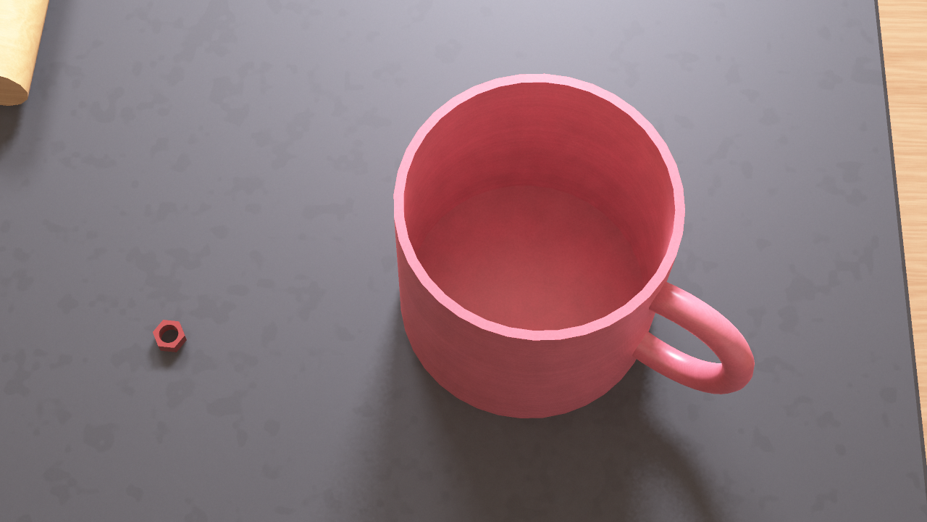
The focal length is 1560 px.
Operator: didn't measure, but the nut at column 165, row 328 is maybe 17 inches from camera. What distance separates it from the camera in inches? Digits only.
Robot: 21.2
